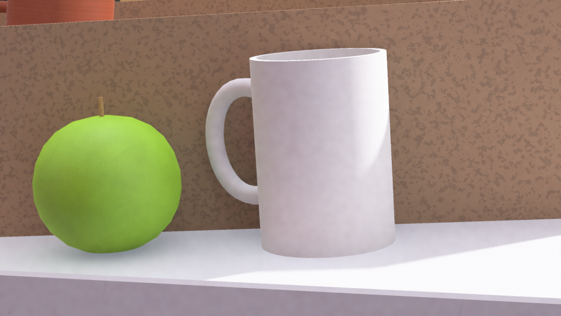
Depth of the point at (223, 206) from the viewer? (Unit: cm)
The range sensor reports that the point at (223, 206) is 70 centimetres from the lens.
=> In camera coordinates, the point at (223, 206) has a depth of 70 centimetres.
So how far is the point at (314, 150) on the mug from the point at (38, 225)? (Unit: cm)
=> Measured point to point, the point at (314, 150) on the mug and the point at (38, 225) are 18.9 centimetres apart.
